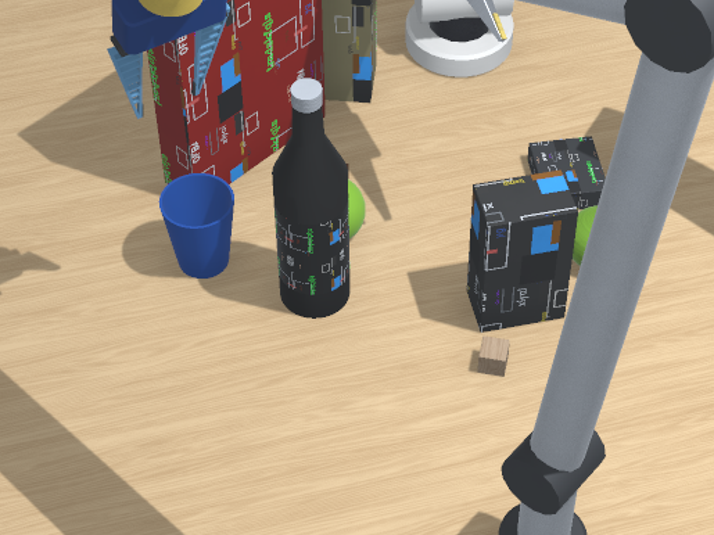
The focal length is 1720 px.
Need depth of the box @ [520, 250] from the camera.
1729 mm.
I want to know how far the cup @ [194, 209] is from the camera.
1873 mm.
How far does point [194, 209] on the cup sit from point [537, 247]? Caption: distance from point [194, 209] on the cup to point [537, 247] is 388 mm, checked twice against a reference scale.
388 mm.
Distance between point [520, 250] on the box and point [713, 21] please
713 mm.
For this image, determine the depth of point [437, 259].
1890 mm.
